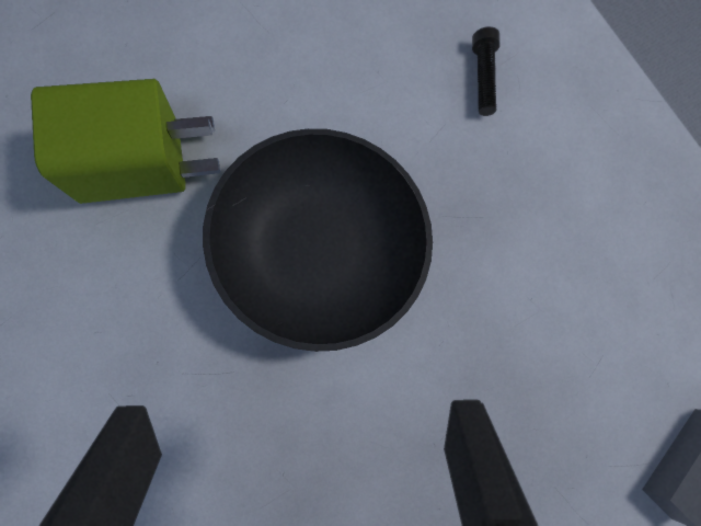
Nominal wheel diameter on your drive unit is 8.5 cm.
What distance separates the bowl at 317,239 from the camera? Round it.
22 cm
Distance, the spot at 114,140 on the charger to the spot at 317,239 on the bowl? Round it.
10 cm
